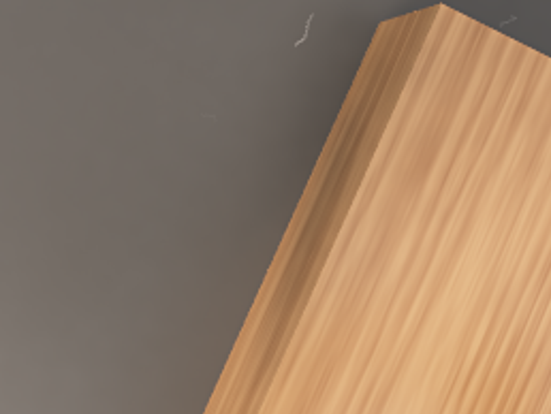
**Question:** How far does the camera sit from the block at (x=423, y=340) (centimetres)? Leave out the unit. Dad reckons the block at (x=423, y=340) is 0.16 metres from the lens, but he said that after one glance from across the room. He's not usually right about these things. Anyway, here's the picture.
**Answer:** 10.9

